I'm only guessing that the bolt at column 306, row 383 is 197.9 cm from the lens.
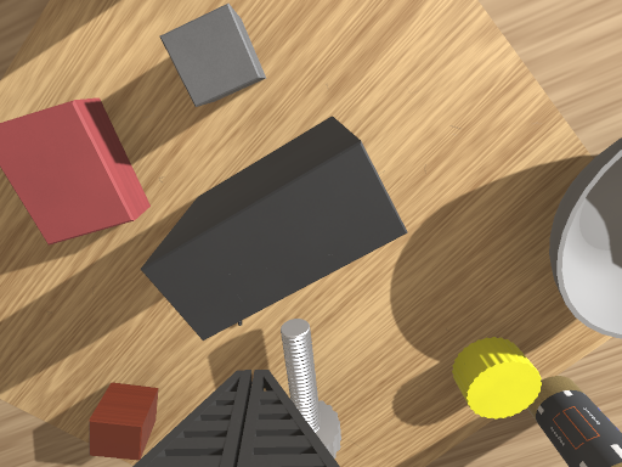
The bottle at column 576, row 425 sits 26.3 cm from the camera.
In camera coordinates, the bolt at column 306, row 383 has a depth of 25 cm.
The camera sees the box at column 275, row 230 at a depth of 13.6 cm.
